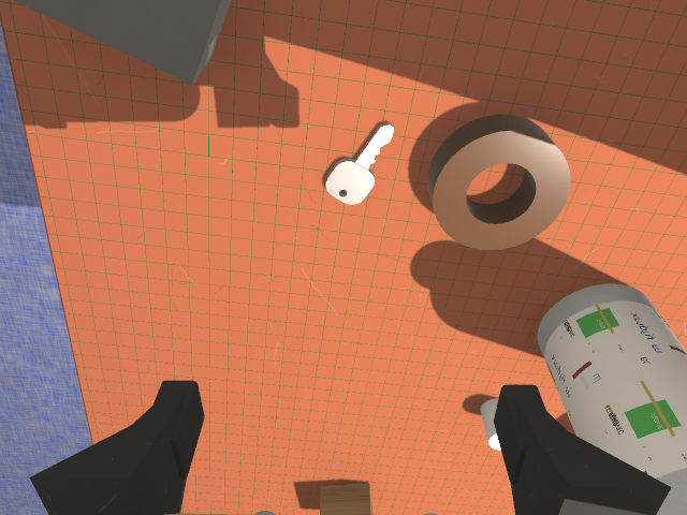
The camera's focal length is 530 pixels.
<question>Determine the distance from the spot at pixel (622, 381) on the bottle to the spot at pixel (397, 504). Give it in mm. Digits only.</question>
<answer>250</answer>
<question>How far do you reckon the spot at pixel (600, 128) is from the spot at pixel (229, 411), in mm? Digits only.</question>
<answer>285</answer>
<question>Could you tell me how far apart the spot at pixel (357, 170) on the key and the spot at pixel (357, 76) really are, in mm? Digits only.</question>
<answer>44</answer>
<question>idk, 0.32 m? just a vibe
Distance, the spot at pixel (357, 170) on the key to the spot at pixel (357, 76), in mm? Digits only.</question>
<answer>44</answer>
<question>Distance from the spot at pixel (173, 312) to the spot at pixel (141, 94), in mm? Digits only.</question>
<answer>130</answer>
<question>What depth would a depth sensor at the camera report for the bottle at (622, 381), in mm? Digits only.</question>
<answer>253</answer>
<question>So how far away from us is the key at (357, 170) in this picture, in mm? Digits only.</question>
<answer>257</answer>
